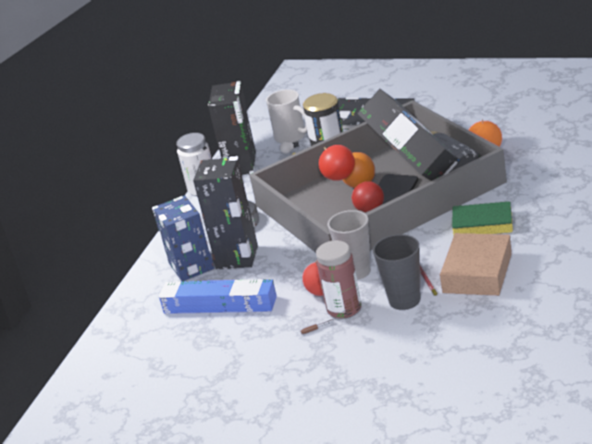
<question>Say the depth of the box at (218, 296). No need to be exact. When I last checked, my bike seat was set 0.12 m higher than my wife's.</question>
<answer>~2.2 m</answer>
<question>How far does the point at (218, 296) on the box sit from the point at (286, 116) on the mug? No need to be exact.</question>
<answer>~0.6 m</answer>
